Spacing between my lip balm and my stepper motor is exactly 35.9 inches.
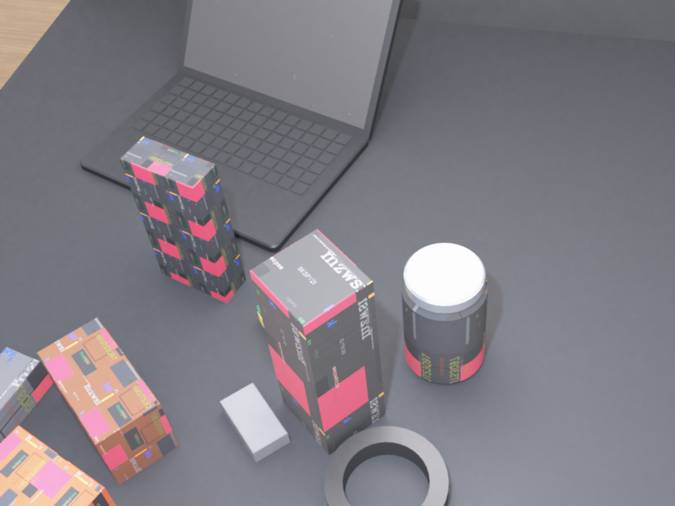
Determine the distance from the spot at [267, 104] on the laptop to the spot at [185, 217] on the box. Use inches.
12.7
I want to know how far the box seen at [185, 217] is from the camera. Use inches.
34.5
